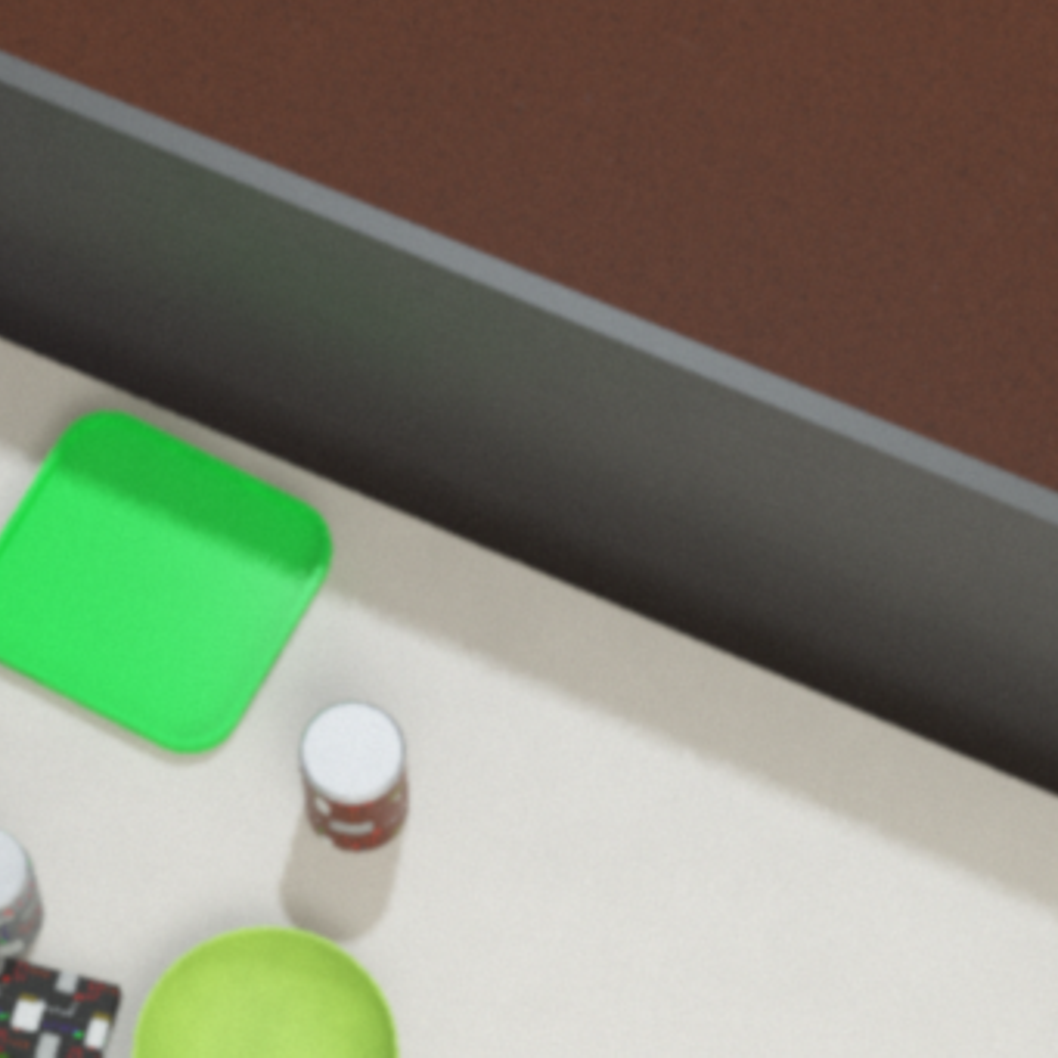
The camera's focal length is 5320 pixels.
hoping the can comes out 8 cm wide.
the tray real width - 22 cm
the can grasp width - 7 cm
